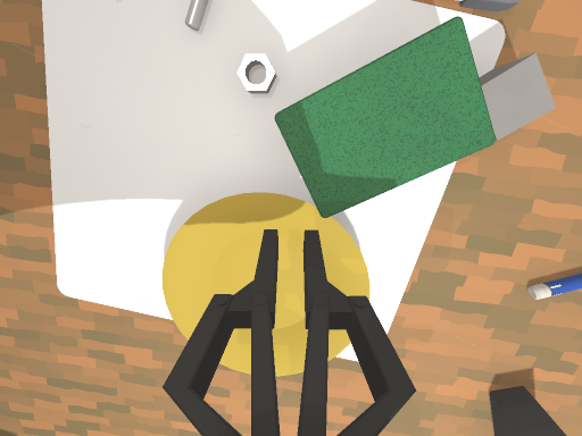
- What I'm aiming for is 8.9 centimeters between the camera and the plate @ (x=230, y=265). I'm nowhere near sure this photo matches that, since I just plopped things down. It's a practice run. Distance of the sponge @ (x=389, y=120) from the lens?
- 13 centimeters
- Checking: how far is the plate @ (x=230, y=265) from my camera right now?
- 19.9 centimeters
